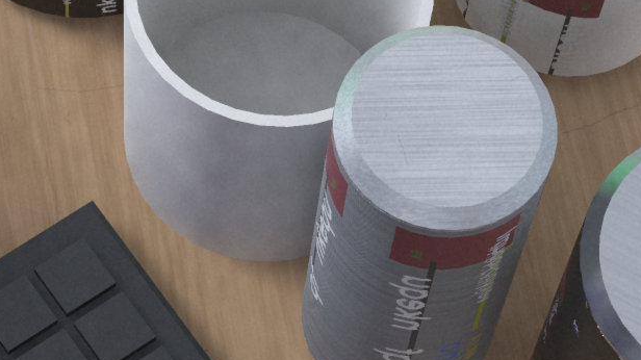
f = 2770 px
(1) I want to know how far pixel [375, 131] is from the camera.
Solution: 64.4 cm
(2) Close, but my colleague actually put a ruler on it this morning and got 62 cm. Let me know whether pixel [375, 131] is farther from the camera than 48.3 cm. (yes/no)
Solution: yes
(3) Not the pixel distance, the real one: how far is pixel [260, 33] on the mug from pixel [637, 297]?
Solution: 17.5 cm
